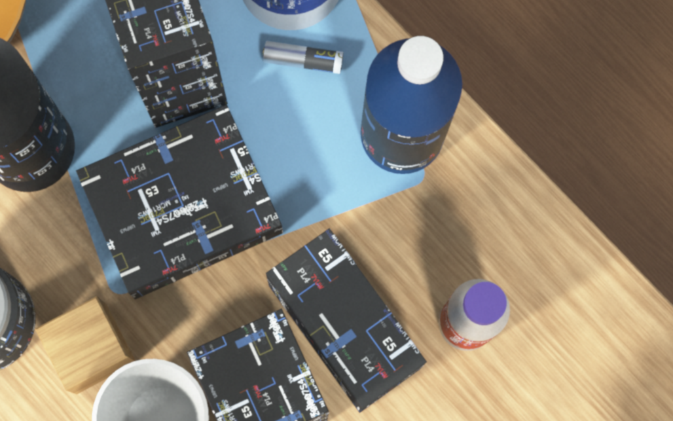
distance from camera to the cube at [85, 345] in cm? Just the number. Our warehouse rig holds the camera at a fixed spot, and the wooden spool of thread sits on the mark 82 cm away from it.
107.2
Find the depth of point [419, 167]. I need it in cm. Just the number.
114.2
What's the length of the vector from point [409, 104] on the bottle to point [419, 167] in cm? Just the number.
16
